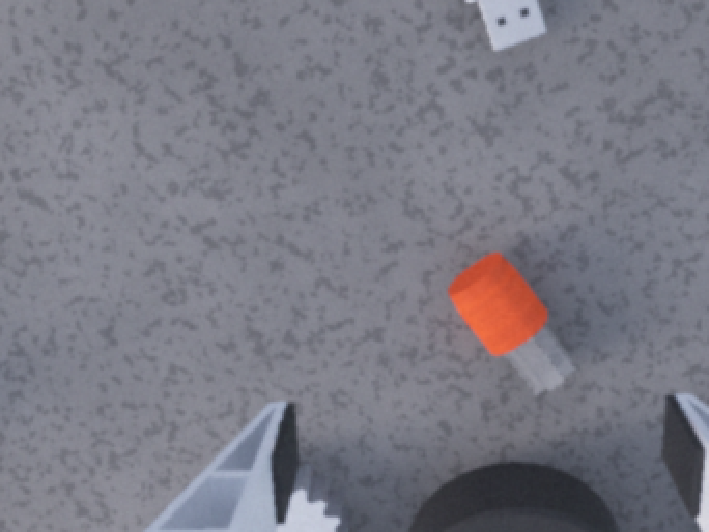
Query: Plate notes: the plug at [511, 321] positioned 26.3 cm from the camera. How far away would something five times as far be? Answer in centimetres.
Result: 131.5 cm
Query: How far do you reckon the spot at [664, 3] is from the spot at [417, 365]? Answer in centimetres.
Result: 13.4 cm
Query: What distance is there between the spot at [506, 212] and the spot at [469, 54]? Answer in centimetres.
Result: 4.9 cm
